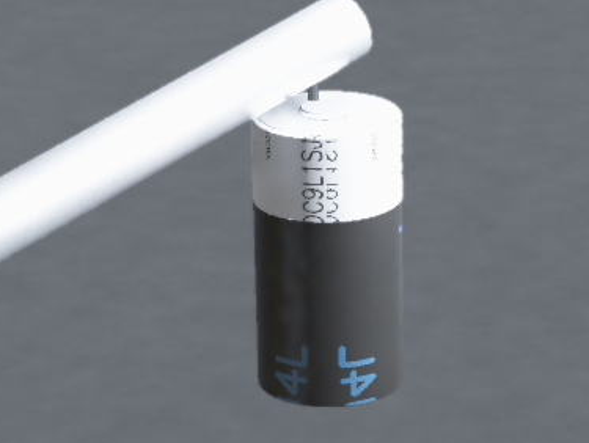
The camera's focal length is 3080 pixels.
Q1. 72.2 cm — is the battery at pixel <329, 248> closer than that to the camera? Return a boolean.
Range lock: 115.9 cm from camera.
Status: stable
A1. False

